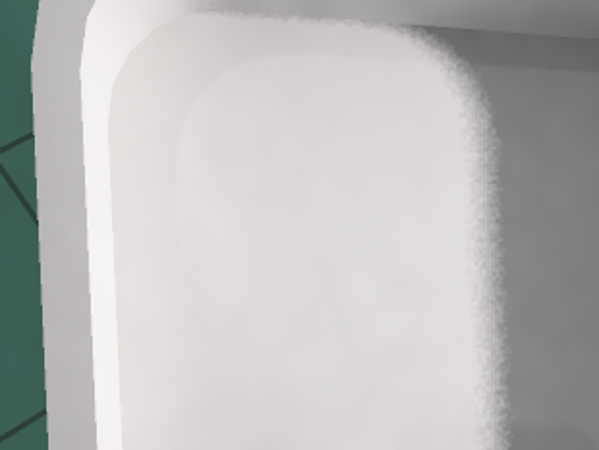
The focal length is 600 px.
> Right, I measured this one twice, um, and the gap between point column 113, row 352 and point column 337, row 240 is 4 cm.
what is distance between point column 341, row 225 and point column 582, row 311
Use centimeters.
5
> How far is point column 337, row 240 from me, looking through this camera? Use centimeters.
10
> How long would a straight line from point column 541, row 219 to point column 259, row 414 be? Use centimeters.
6
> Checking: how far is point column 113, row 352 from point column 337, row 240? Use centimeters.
4
